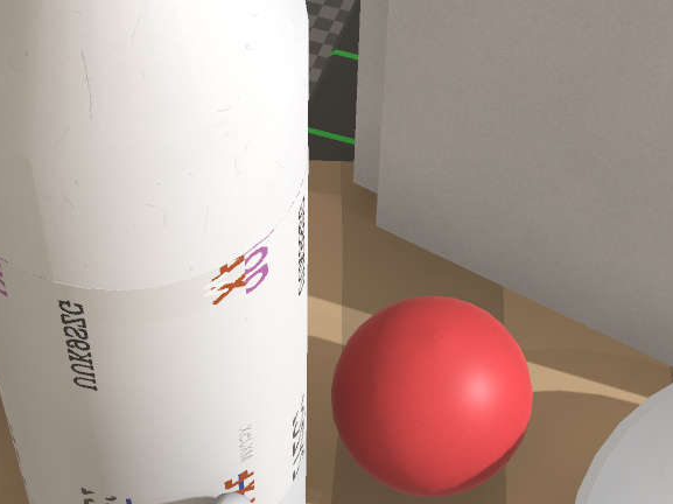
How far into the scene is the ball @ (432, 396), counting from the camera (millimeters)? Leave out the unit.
435
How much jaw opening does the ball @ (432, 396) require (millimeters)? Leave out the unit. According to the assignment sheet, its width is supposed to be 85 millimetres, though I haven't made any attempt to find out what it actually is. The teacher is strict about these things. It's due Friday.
55
